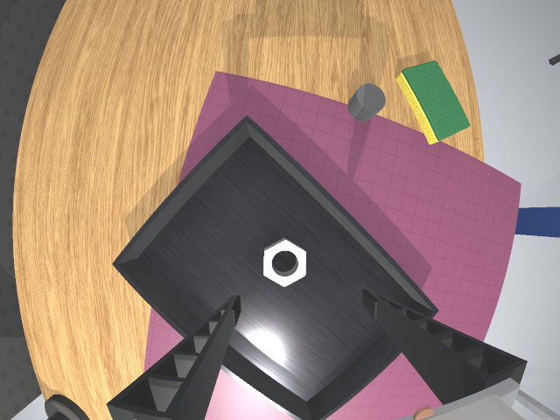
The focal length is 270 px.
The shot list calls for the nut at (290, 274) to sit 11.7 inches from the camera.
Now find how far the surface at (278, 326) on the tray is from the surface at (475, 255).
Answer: 10.1 inches
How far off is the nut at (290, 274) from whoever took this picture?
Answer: 9.8 inches
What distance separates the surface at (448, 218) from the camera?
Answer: 10.9 inches
